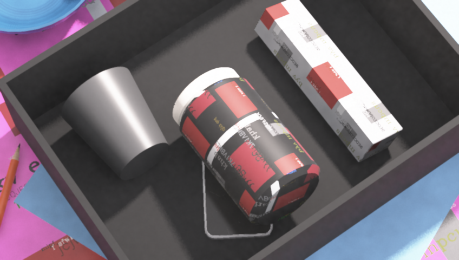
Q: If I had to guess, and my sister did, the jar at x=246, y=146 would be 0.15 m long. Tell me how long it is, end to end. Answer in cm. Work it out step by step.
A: Distance ≈ 130.1 cm
Edges: (193, 80), (296, 209)
Apparent size = √((296 − 193)² + (209 − 80)²) = 165 px
Focal length ≈ 1280 px
True size = distance × apparent size ÷ focal length = 130.1 × 165 ÷ 1280 = 16.8 cm
